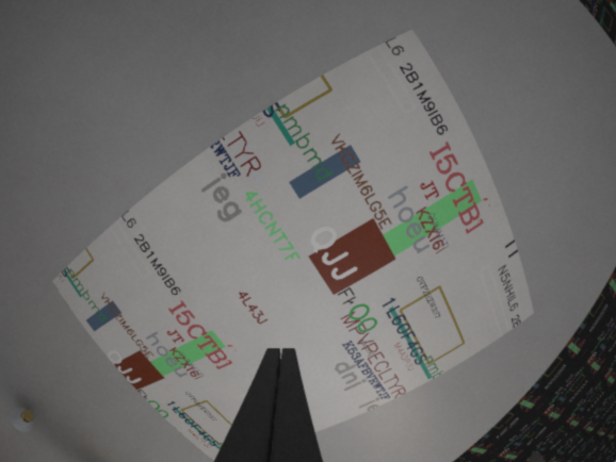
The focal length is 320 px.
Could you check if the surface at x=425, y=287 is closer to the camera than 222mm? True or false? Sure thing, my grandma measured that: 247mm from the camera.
False.
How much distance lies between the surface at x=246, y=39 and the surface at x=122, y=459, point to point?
Around 545mm.
